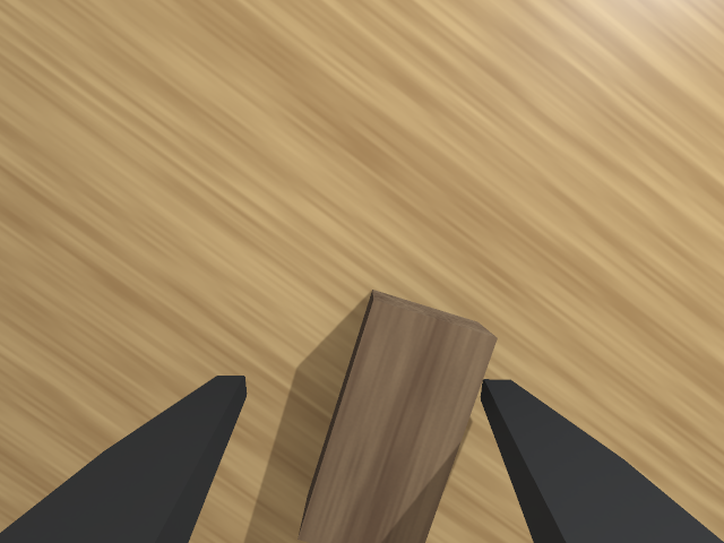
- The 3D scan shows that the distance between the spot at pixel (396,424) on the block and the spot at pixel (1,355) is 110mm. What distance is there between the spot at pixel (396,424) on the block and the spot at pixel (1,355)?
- 110mm.
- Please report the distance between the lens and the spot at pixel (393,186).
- 105mm.
